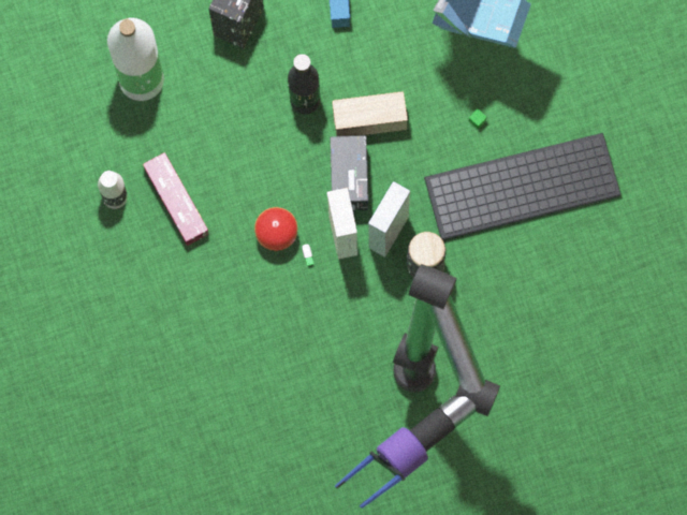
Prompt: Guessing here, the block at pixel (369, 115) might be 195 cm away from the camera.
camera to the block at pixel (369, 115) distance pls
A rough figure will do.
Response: 505 cm

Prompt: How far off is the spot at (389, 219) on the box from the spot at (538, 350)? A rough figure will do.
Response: 40 cm

